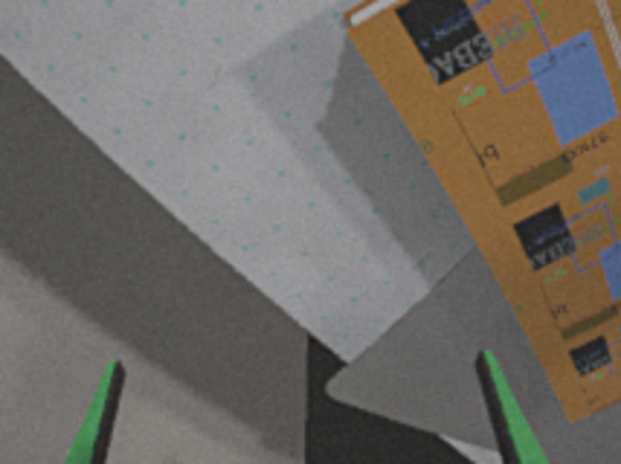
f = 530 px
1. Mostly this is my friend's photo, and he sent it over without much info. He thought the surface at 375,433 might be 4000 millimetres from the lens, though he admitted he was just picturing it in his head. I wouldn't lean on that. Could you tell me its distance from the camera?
1851 millimetres
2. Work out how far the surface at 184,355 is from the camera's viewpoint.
657 millimetres
